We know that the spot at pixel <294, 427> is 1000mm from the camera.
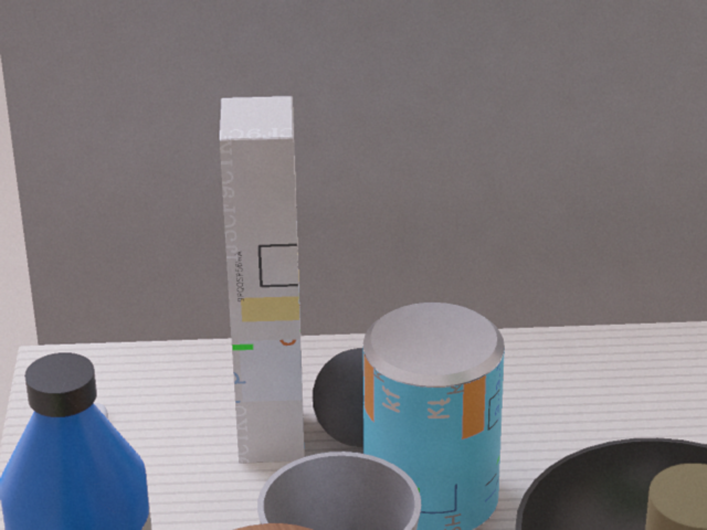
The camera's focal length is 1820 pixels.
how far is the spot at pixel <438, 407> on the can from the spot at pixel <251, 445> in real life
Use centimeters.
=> It comes to 14.4 cm.
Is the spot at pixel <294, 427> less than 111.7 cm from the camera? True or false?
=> true
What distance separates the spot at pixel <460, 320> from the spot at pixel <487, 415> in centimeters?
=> Straight line: 5.2 cm.
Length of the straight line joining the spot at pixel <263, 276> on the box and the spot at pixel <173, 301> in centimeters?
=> It comes to 31.4 cm.
